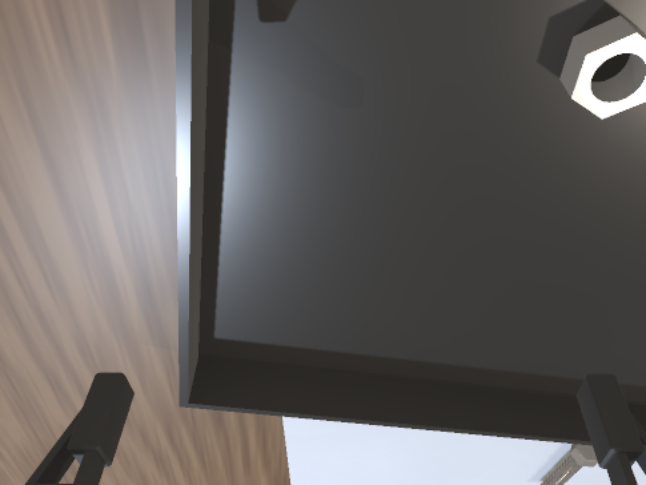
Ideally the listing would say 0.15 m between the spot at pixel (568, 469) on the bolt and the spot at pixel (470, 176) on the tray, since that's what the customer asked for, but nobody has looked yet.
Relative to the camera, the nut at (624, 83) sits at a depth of 0.134 m.
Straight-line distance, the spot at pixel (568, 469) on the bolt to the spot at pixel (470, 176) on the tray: 0.202 m.
